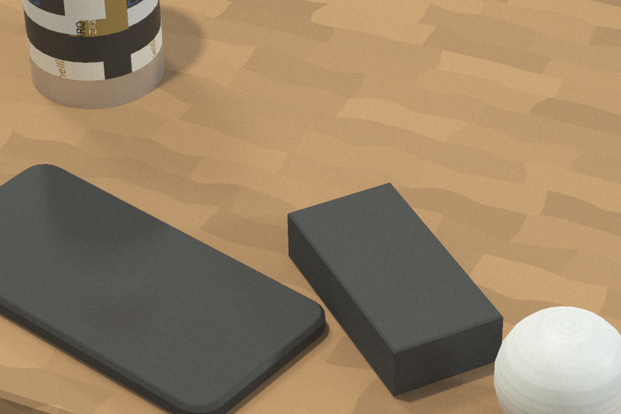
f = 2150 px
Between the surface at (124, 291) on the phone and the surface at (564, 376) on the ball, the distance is 182 mm.
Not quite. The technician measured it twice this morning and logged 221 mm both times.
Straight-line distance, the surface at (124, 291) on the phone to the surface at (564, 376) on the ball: 221 mm.
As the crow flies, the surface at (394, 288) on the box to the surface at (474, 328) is 43 mm.
